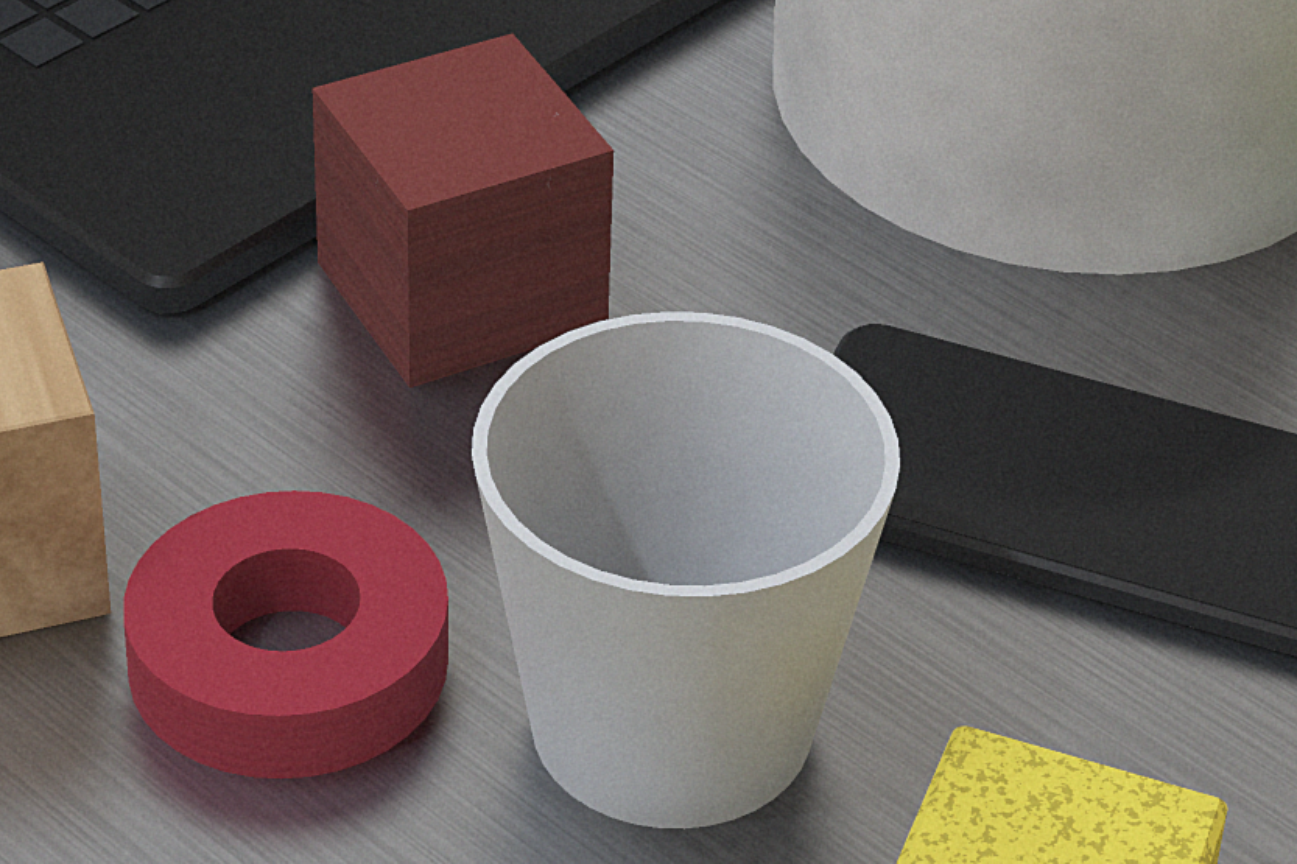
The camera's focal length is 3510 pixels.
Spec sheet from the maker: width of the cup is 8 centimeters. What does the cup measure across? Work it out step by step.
Real size ≈ 8.0 cm (from the question)
No estimate is needed, so the answer is 8.0 cm.
